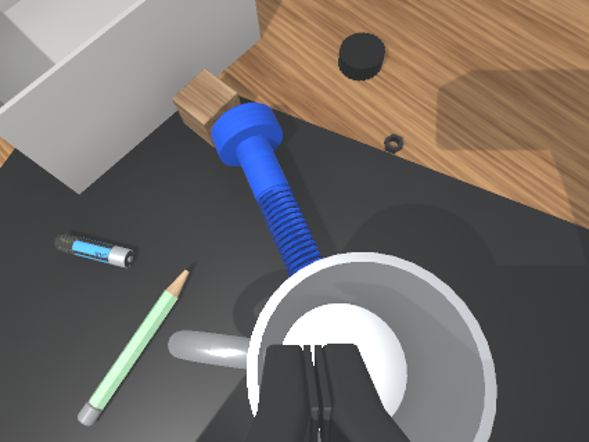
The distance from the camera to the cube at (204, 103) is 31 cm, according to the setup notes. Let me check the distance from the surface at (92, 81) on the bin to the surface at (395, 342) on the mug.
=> 26.8 cm
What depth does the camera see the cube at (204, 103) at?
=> 31 cm
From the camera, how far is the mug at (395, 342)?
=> 27.9 cm
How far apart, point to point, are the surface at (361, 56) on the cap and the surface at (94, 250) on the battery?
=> 26.3 cm
